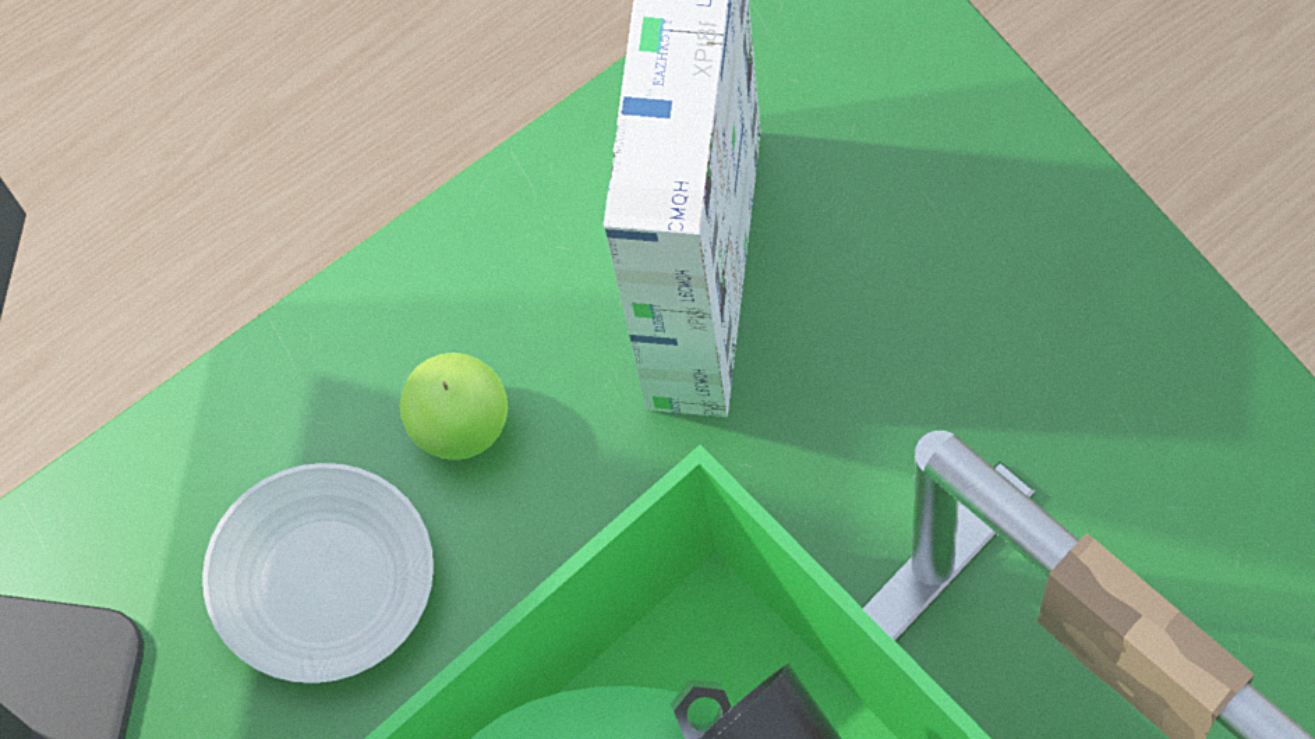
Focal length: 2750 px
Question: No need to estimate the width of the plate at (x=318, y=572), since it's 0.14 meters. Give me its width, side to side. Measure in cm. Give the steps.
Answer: Physical size: about 14.0 cm, as given
No estimate is needed, so the answer is 14.0 cm.
